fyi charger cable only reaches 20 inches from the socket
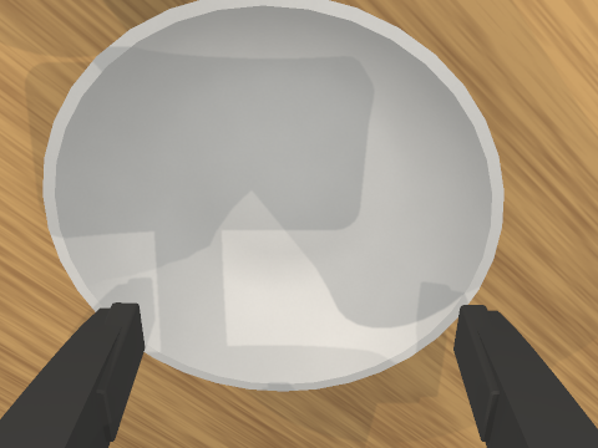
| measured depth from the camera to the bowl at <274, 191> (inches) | 8 |
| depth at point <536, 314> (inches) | 9 |
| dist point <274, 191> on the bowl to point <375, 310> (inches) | 2 |
